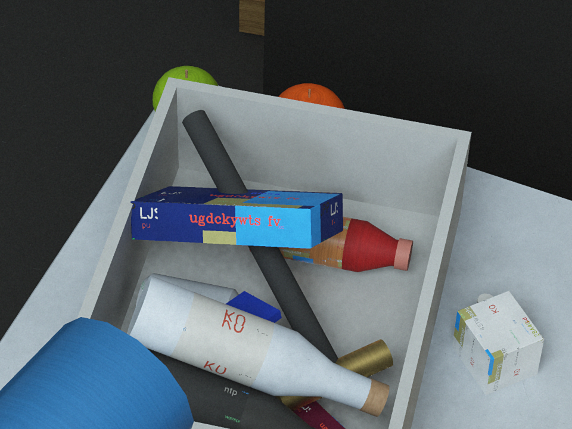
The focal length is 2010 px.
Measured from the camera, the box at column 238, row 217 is 1.82 m away.
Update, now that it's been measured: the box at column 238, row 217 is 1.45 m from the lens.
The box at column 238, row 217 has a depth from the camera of 1.45 m.
